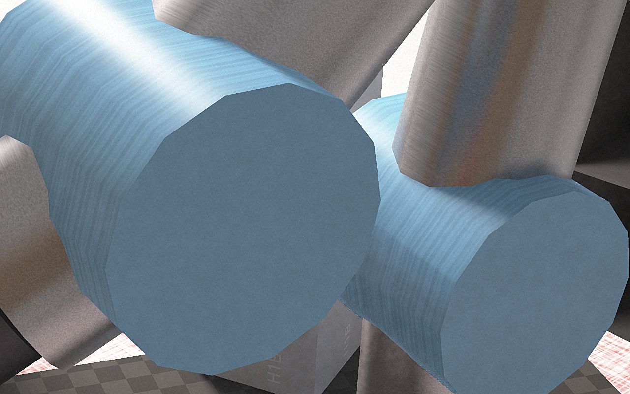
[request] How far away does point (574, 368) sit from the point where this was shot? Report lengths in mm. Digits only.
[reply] 789
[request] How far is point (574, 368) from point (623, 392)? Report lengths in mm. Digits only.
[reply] 251
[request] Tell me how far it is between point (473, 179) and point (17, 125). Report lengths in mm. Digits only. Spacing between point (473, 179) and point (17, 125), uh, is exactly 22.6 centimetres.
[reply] 226
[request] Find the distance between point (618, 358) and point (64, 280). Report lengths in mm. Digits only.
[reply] 557
